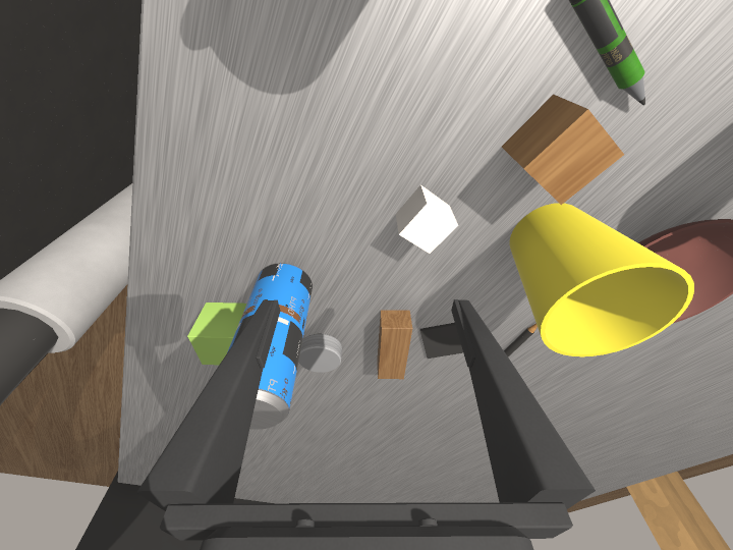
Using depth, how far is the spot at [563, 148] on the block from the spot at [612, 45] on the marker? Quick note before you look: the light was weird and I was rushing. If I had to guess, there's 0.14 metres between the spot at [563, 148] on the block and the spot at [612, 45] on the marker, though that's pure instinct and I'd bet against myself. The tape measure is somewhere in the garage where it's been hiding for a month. 0.06 metres
